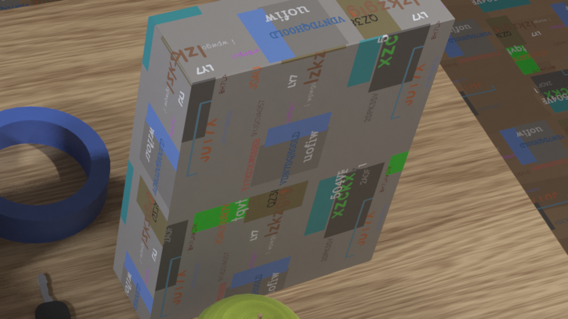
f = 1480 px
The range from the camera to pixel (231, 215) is 89 centimetres.
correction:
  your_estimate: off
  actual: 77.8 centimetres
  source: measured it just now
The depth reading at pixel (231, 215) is 77.8 centimetres.
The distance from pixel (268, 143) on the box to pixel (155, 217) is 7.4 centimetres.
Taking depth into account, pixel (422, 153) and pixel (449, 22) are 22.3 centimetres apart.
